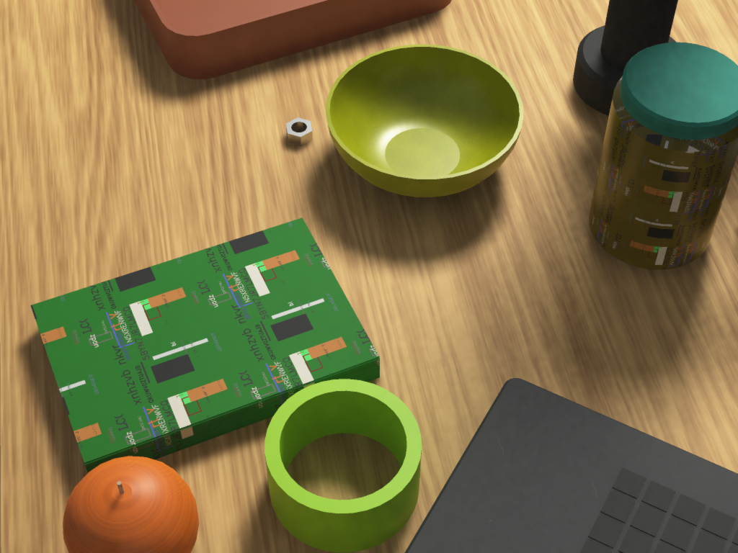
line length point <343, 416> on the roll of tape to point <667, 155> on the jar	10 inches.
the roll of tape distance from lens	31 inches.
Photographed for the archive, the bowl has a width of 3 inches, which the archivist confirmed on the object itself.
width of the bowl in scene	3 inches.
